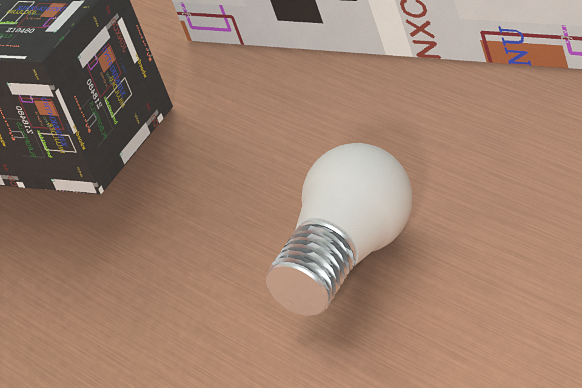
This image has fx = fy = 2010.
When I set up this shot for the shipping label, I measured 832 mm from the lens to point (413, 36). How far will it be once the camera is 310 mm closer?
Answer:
Going by the figure you gave, it's 522 mm.
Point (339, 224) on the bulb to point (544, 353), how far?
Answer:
I get 89 mm.
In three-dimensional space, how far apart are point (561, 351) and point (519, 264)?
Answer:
52 mm
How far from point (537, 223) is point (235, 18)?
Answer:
It comes to 211 mm.
